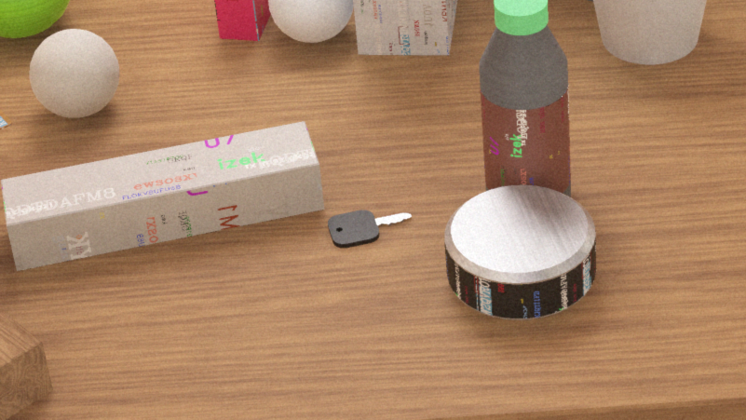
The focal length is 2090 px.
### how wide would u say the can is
83 mm

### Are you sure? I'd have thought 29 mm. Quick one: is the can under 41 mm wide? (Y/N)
N

